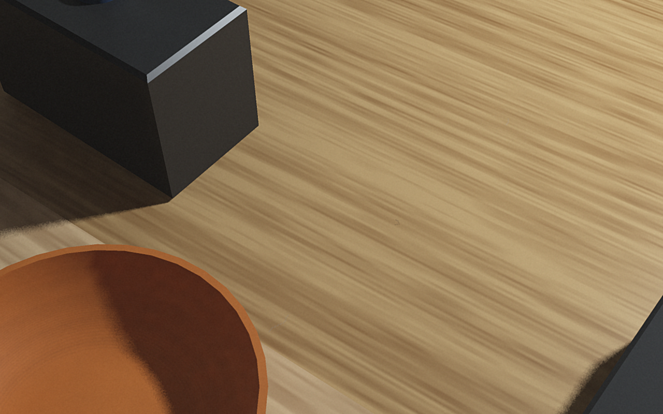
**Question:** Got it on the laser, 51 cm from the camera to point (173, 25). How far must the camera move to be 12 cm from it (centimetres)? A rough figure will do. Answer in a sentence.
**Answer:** That would be 39 cm.

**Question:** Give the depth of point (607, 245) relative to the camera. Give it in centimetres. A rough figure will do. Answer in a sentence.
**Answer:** The depth is 53 cm.

